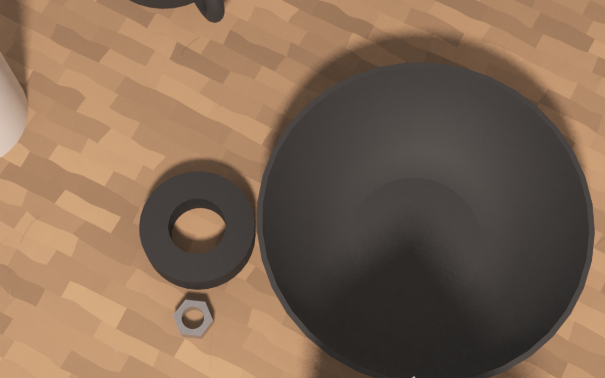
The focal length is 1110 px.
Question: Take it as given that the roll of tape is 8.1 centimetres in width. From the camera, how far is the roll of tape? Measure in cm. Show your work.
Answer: Actual size = 8.1 cm, as given
Endpoints: (145, 253), (251, 207)
Size in pixels = sqrt((251 - 145)**2 + (253 - 207)**2) = 116 px
Depth = focal length * actual size / size in pixels = 1110 * 8.1 / 116 = 77.5 cm
